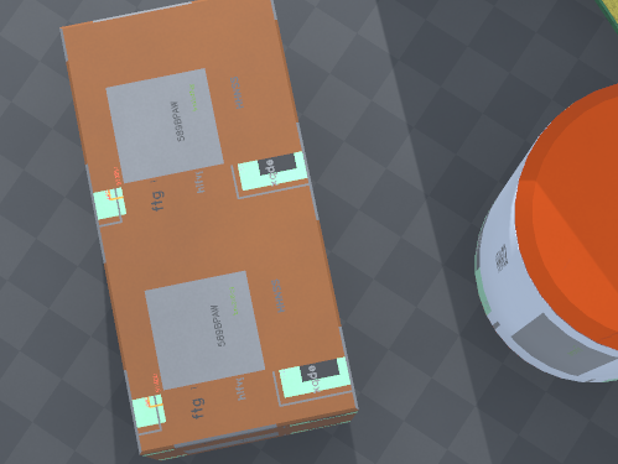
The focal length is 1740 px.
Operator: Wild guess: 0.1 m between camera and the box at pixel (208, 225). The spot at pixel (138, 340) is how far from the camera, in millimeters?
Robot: 479 mm
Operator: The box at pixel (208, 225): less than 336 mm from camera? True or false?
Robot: false
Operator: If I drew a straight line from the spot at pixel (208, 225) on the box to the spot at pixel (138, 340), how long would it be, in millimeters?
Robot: 37 mm
